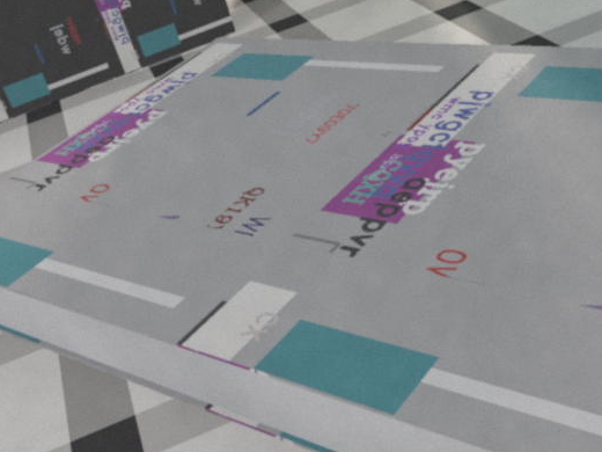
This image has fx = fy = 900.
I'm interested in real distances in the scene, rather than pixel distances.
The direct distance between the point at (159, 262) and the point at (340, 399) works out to 76 mm.
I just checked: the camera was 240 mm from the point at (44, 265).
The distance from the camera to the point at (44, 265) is 240 mm.
